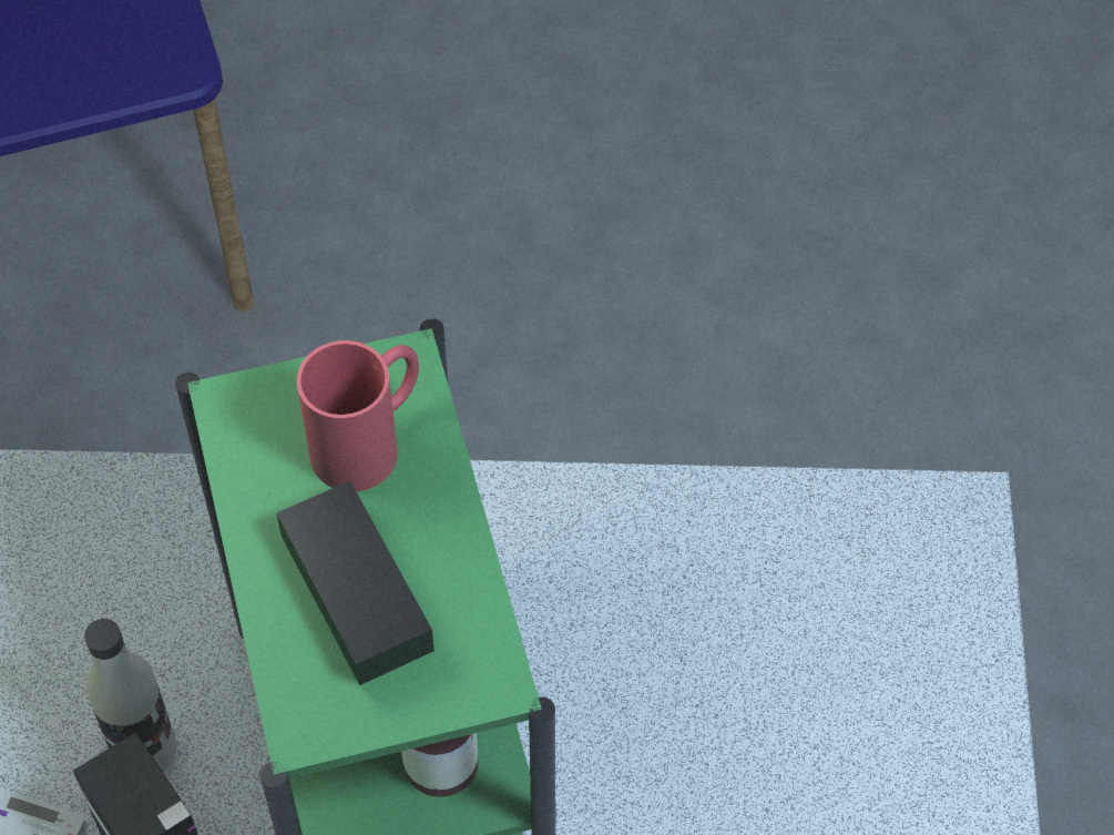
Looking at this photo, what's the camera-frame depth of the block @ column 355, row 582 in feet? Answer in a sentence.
The block @ column 355, row 582 has a depth from the camera of 5.6 feet.
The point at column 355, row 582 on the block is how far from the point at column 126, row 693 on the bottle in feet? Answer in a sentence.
As the crow flies, the point at column 126, row 693 on the bottle to the point at column 355, row 582 on the block is 1.3 feet.
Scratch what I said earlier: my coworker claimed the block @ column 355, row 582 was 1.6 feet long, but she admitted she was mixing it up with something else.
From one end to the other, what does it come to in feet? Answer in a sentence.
The overall length of the block @ column 355, row 582 works out to 0.5 feet.
